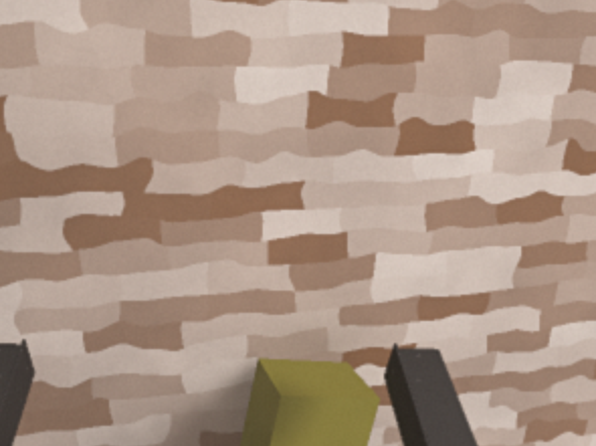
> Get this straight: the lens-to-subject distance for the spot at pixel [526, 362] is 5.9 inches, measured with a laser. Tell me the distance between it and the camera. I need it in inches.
5.9 inches
